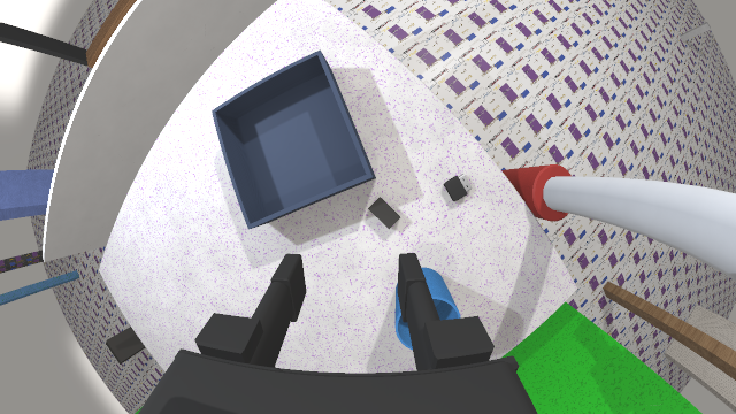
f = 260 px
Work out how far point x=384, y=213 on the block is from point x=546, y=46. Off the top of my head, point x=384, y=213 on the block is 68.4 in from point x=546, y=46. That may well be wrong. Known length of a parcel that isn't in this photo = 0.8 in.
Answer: 53.4 in.
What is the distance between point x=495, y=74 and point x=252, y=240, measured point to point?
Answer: 46.7 in.
